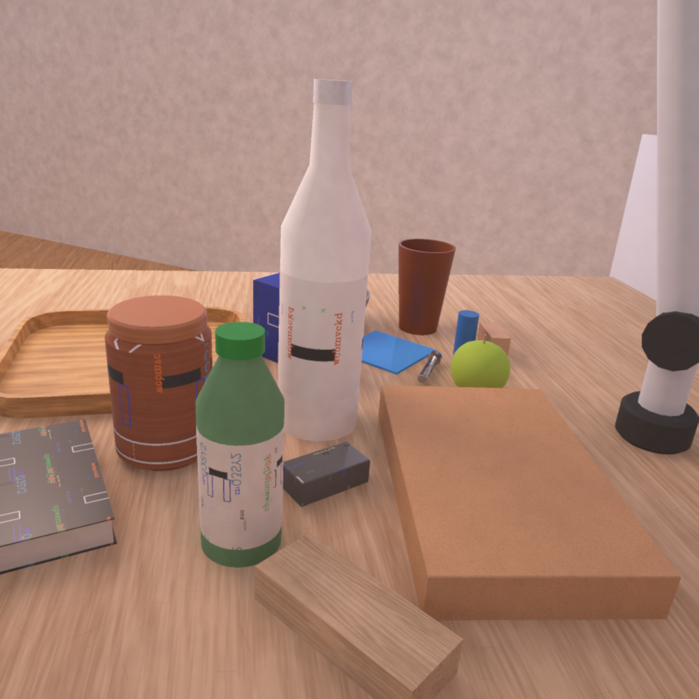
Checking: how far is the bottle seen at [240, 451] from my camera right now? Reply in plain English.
Depth: 388 mm.
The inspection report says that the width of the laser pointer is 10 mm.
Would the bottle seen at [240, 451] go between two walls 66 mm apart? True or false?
True.
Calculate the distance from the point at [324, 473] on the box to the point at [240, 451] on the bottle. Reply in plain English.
Estimated: 118 mm.
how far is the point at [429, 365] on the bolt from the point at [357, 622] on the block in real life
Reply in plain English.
It's about 391 mm.
